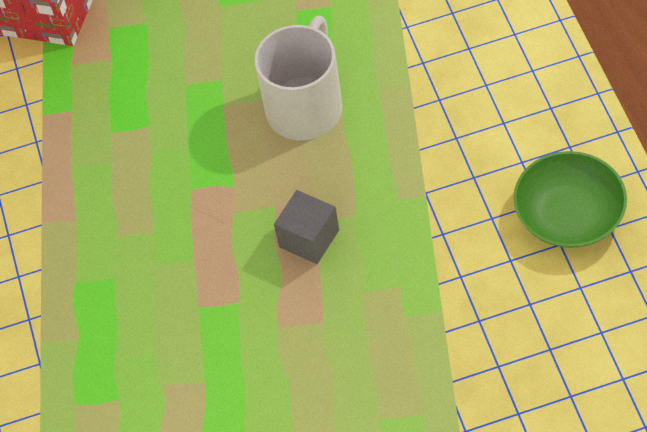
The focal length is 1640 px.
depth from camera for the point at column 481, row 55 1.75 meters
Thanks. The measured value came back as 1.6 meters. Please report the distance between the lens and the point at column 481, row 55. 1.6 meters
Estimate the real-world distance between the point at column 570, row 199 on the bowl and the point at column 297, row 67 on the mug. 0.3 meters
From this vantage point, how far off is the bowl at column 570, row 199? 1.5 meters
